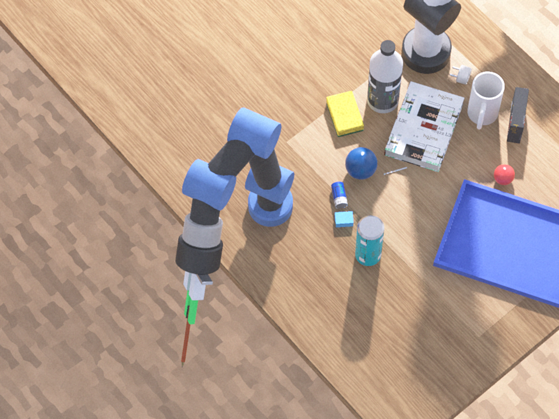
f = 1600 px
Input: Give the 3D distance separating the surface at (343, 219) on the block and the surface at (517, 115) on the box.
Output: About 0.42 metres apart.
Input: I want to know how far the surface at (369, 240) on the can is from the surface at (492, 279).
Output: Approximately 0.27 metres.
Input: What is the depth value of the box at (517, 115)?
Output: 3.3 metres, roughly.
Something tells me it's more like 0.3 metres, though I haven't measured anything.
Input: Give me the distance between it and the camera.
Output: 3.3 metres from the camera.
